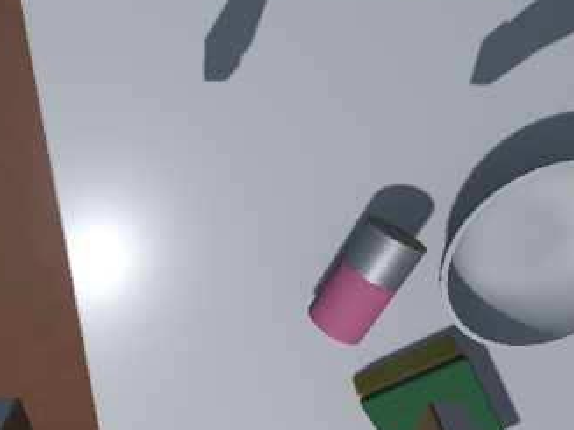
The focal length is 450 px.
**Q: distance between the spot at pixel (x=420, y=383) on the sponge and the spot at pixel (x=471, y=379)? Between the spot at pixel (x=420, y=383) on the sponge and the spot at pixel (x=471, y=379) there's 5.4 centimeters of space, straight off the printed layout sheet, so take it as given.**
5.4 centimeters, going by the figure you gave.

